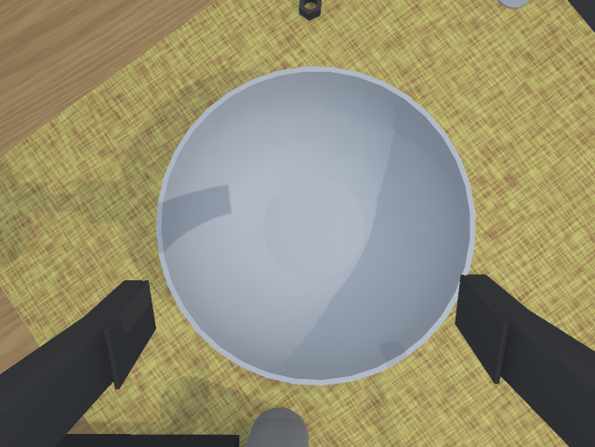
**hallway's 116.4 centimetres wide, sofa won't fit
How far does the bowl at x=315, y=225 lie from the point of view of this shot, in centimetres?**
28.4

